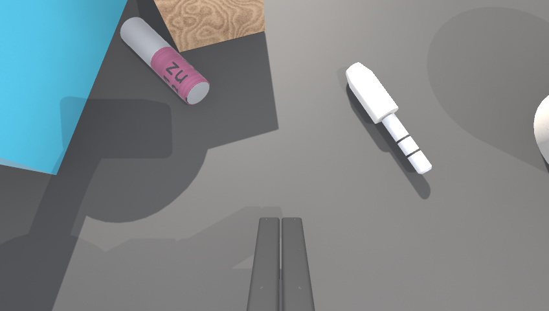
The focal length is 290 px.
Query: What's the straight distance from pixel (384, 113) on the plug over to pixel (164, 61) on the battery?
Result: 102 millimetres
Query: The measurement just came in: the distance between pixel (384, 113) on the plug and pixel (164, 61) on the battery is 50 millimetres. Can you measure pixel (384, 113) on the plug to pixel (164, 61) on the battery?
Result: 50 millimetres
